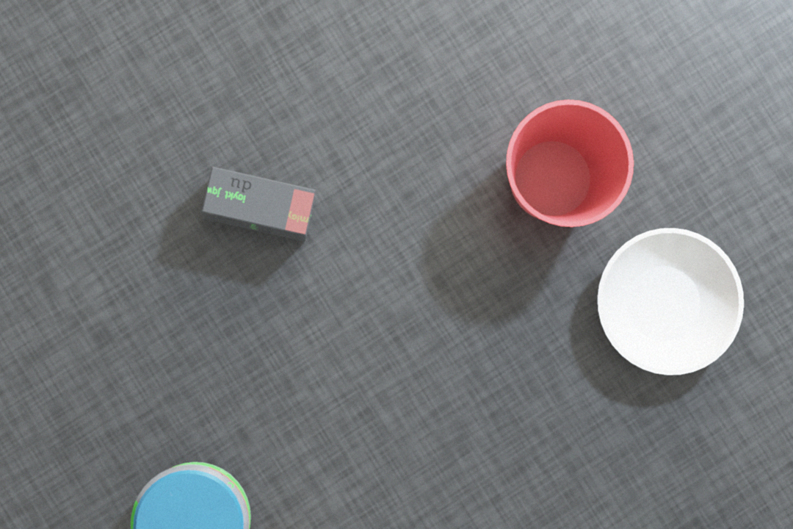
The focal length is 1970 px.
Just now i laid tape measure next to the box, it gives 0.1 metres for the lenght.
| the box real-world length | 0.1 metres |
